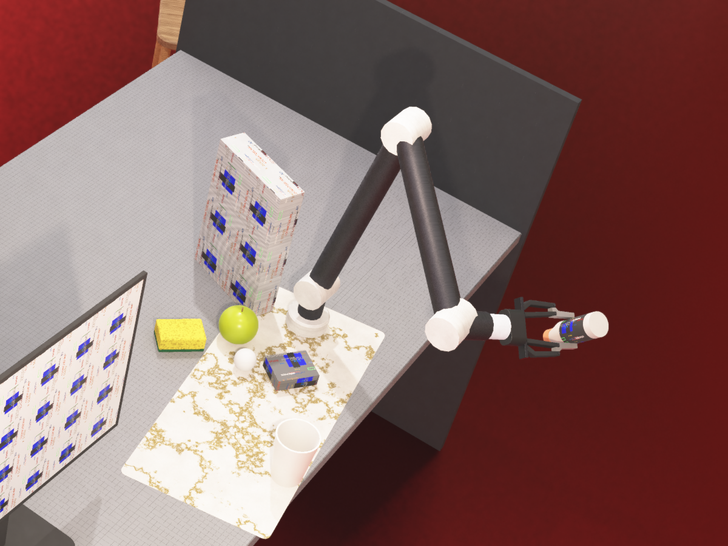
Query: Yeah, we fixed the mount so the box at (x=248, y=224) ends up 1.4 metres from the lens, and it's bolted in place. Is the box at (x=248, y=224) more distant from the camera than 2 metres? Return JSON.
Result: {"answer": false}
